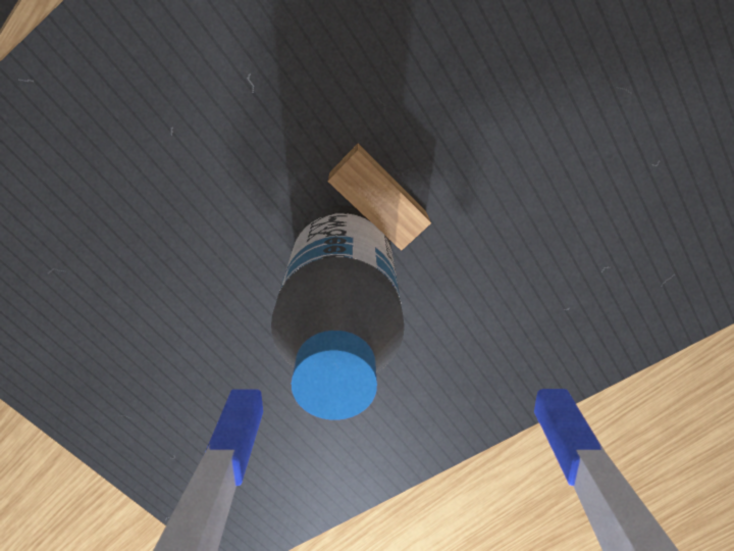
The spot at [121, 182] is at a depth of 0.262 m.
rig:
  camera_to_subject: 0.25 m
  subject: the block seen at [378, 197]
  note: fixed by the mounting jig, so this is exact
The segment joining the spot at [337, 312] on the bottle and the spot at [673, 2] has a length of 0.221 m.
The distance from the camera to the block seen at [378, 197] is 0.25 m.
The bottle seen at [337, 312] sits 0.182 m from the camera.
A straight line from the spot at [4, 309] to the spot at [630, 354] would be 0.397 m long.
